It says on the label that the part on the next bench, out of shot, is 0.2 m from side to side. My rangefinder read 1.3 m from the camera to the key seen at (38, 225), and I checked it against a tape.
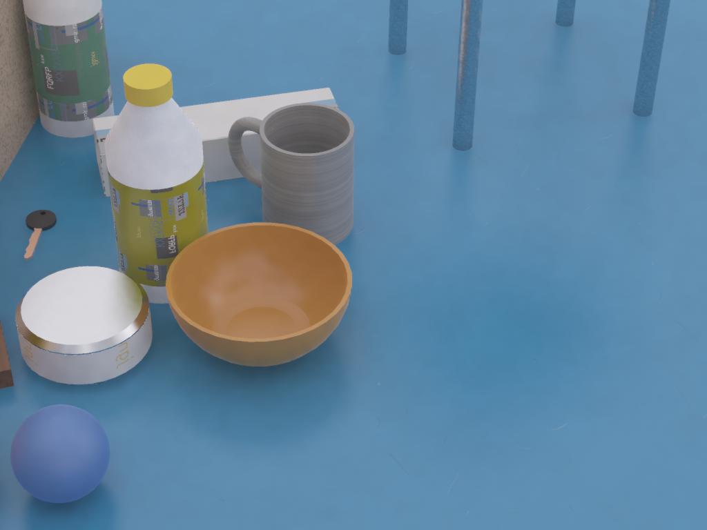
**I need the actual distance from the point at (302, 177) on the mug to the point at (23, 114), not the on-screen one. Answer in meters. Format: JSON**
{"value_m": 0.324}

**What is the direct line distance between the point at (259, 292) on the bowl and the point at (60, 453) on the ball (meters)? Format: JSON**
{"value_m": 0.268}

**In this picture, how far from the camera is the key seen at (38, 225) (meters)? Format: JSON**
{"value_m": 1.3}

